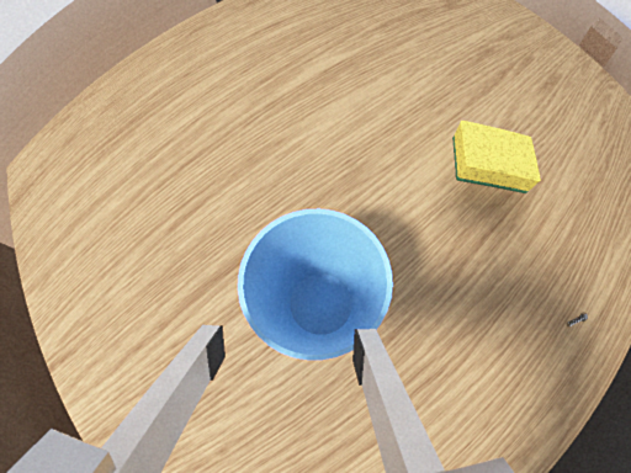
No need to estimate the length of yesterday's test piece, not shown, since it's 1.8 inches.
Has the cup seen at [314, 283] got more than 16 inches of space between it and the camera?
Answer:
no
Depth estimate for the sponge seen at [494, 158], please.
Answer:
roughly 11 inches
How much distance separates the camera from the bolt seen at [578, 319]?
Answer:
roughly 9.6 inches
